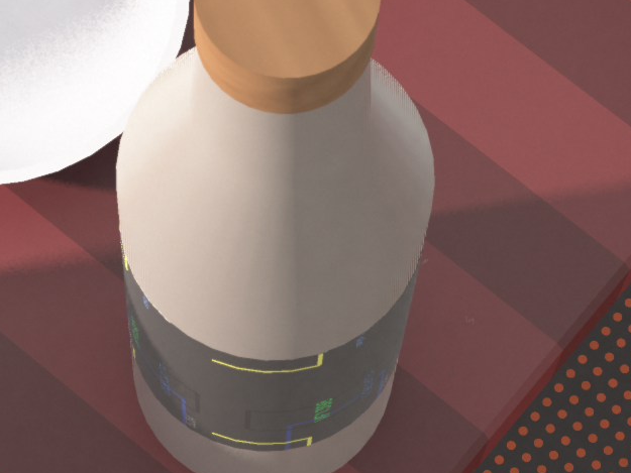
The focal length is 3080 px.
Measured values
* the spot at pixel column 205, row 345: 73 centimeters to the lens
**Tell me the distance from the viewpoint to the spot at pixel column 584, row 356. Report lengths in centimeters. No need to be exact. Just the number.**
170

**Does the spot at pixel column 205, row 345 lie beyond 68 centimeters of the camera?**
Yes.

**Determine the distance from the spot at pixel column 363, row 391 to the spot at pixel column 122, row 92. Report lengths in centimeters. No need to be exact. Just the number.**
13

